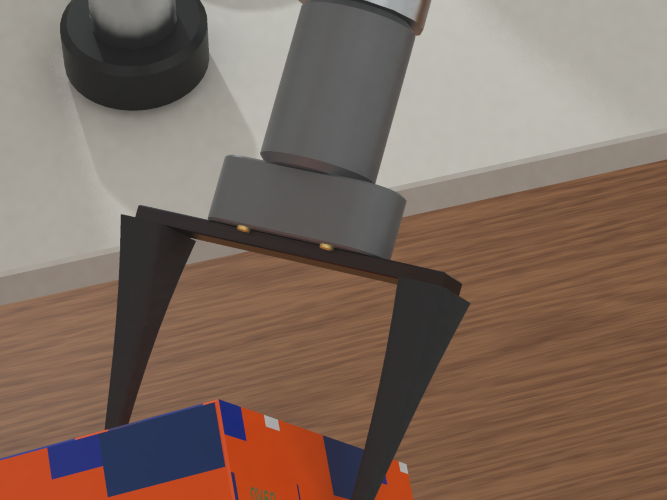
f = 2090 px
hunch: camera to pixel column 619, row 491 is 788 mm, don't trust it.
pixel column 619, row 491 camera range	1807 mm
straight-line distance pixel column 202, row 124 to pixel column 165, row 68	39 mm
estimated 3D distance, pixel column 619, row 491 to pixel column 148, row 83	800 mm
